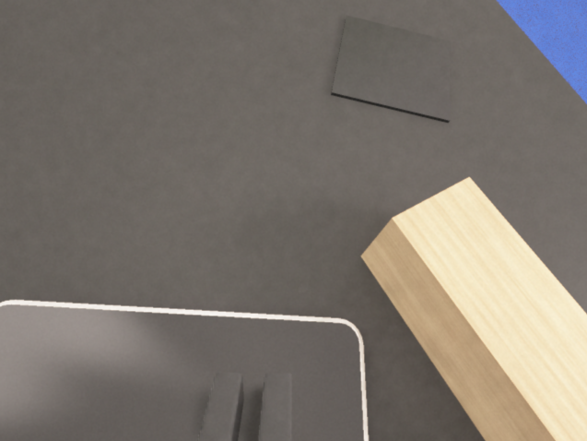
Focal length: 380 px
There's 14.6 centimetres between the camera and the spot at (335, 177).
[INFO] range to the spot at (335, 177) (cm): 14.6
